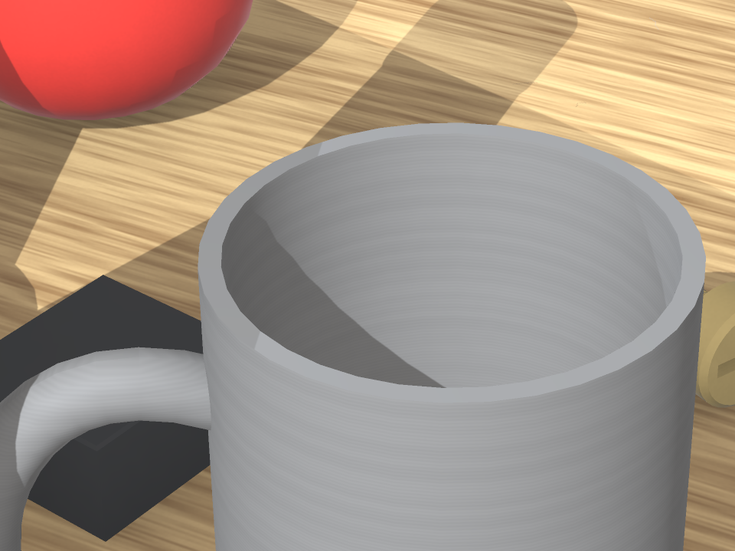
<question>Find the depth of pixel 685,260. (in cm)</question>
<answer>30.7 centimeters</answer>
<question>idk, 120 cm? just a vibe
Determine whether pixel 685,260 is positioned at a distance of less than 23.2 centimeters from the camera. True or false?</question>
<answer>false</answer>
